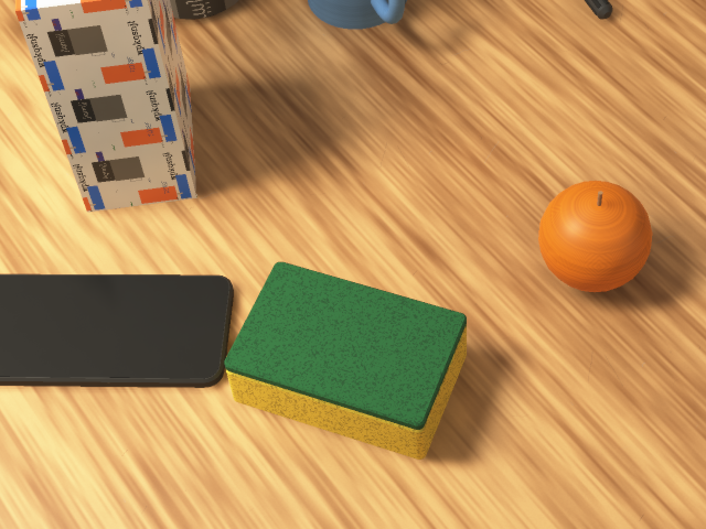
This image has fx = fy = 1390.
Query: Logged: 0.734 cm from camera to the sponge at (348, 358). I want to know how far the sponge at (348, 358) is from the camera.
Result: It looks closer to 0.734 meters, so I'd double-check that 0.734 cm.
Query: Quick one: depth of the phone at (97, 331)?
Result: 0.792 meters
